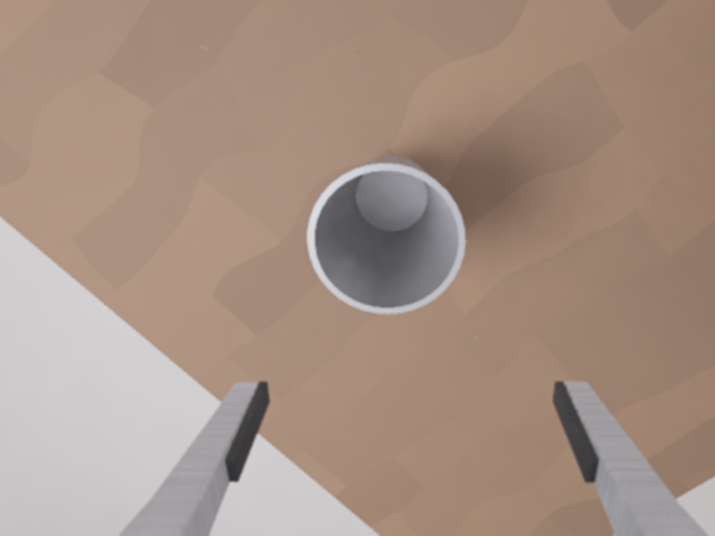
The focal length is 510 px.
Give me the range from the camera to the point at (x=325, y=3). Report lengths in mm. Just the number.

298

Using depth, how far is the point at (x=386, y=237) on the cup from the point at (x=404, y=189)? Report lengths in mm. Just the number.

33

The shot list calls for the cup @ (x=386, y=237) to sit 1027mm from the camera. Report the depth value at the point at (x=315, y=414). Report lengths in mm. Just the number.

401

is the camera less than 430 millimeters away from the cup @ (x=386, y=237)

yes

